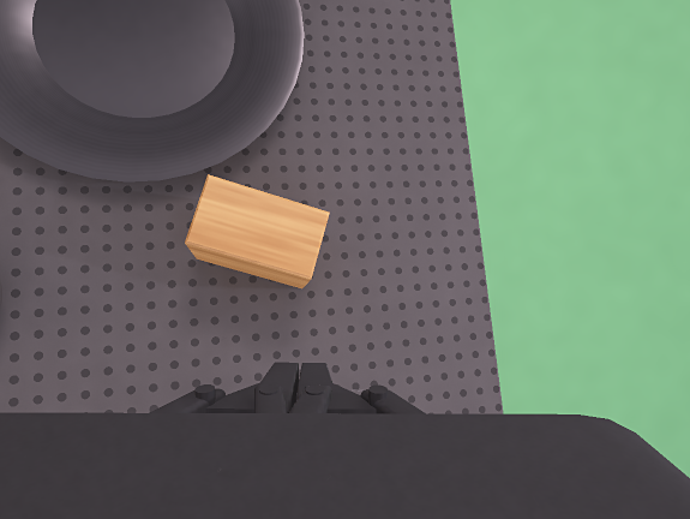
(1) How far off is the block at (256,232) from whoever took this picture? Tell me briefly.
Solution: Approximately 23.9 centimeters.
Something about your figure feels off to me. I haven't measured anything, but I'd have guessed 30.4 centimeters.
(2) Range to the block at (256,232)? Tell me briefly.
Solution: The depth is 23.9 centimeters.
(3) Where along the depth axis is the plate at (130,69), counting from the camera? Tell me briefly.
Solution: Somewhere near 28.8 centimeters.
